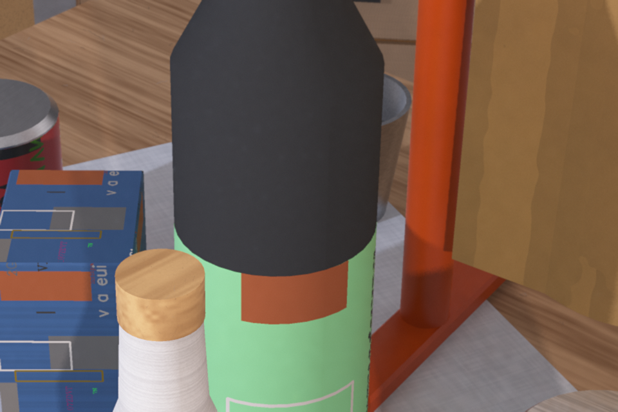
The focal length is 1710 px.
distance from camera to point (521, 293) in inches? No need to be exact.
38

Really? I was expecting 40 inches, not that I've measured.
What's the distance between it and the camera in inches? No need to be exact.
38

